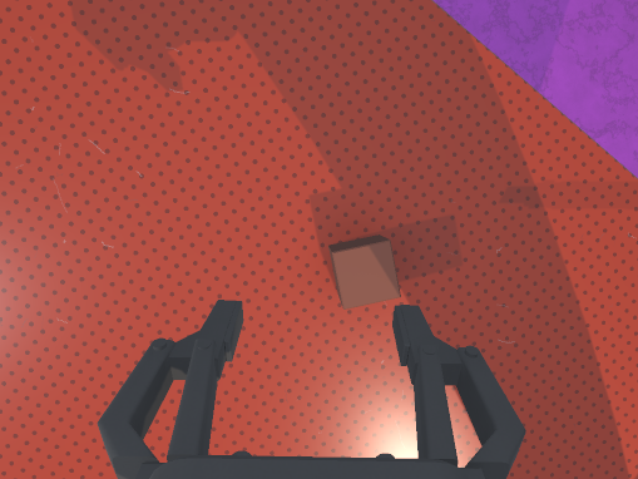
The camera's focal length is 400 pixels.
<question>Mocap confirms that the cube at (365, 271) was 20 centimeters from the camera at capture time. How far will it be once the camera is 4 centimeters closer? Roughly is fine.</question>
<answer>16 centimeters.</answer>
